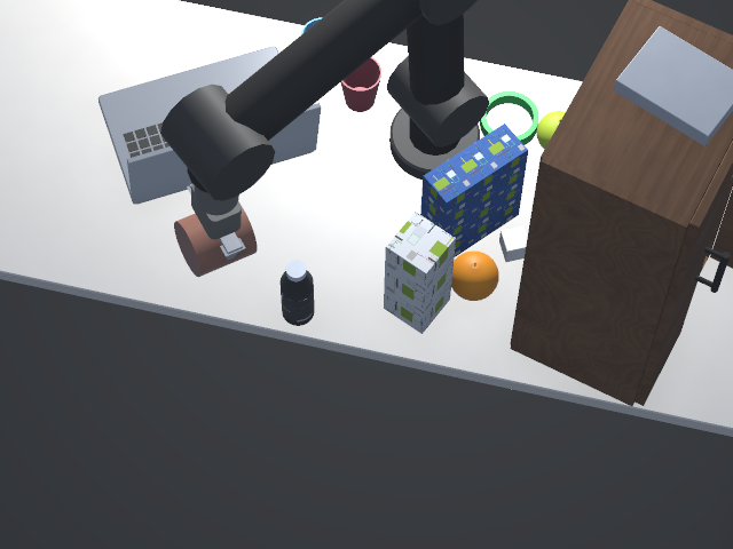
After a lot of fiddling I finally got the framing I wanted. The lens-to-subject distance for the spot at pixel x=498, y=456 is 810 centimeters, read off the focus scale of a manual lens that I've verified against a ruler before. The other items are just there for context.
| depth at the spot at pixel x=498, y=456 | 810 centimeters |
